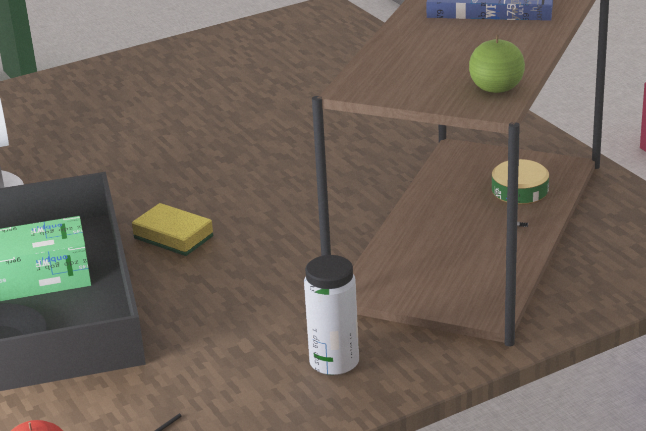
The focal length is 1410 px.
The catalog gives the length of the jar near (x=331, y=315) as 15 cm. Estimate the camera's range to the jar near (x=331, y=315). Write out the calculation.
Actual span ~ 15.0 cm (from the question)
Edges: (328, 255), (334, 374)
Span in the image = sqrt((334 - 328)**2 + (374 - 255)**2) = 119 px
Depth = focal length * actual span / span in the image = 1410 * 15.0 / 119 = 177.7 cm
